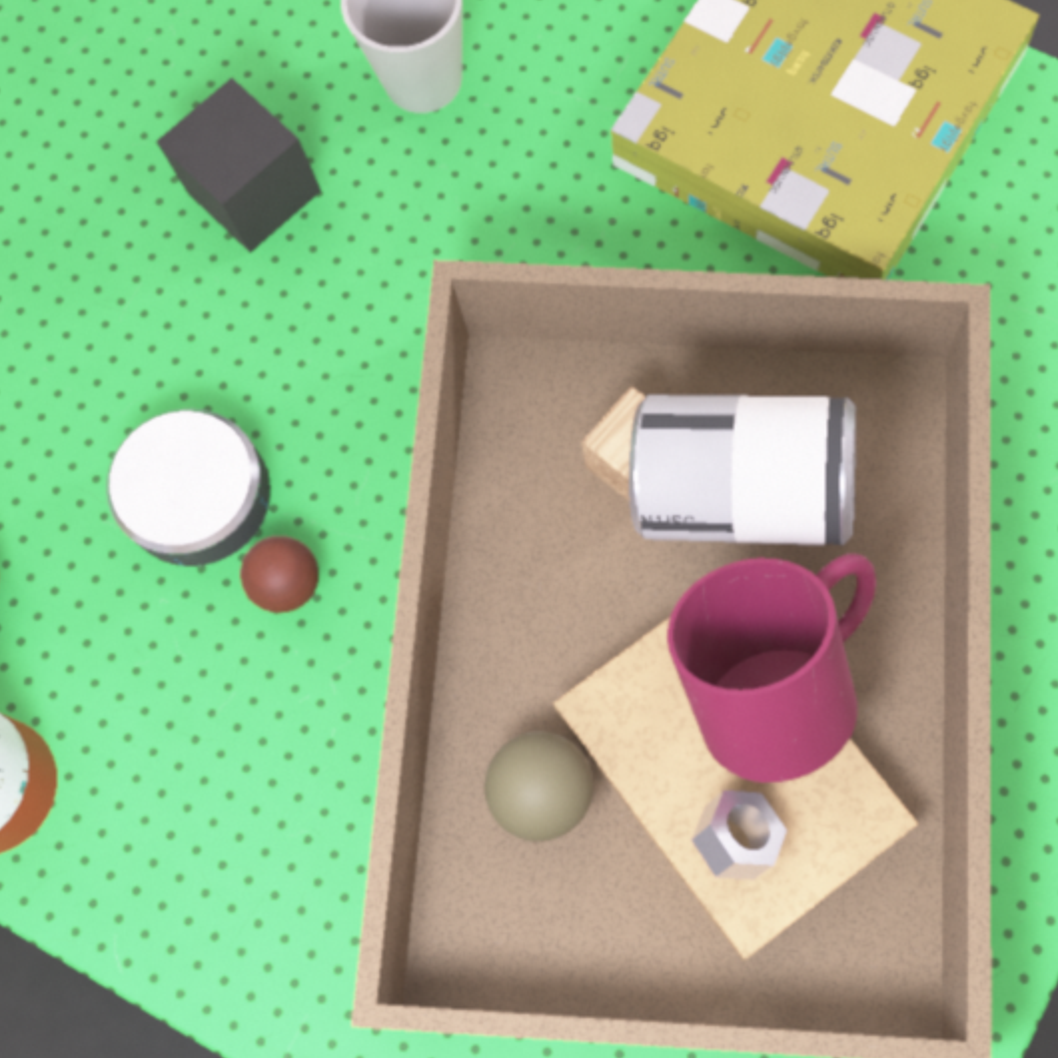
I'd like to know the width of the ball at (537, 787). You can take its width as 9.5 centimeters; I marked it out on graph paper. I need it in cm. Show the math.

Physical size = 9.5 cm (from the question)
Answer: 9.5 cm
